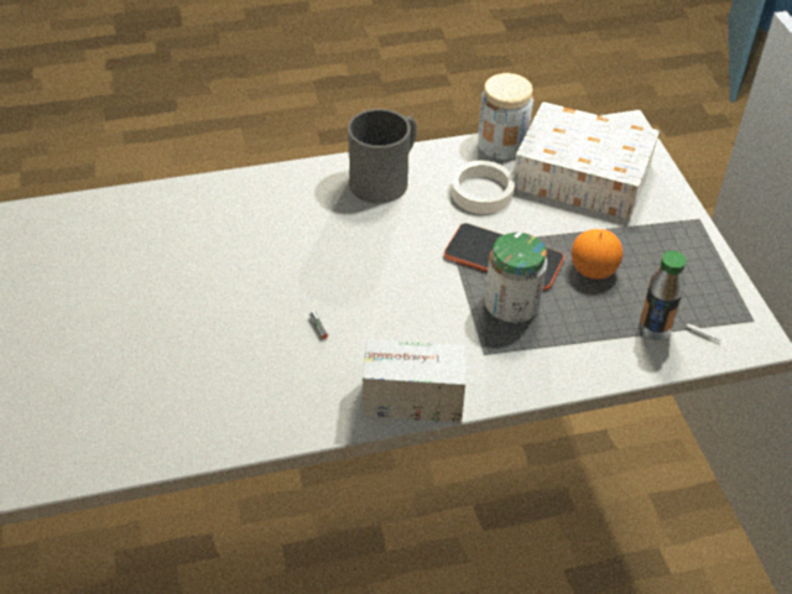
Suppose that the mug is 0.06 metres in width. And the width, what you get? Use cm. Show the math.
Real size = 6.0 cm (your figure)
There's nothing to calculate: the width is 6.0 cm.
